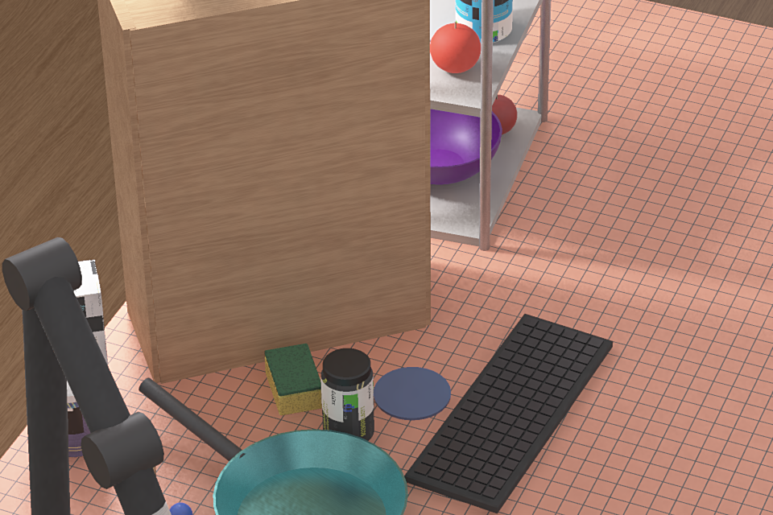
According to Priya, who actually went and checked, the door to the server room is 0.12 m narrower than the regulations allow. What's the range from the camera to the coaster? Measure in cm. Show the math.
Physical size ~ 10.0 cm
Endpoints: (374, 393), (450, 393)
Size in the image = 450 - 374 = 76 px
Focal length ~ 2650 px
Distance = focal length * physical size / size in the image = 2650 * 10.0 / 76 = 348.7 cm
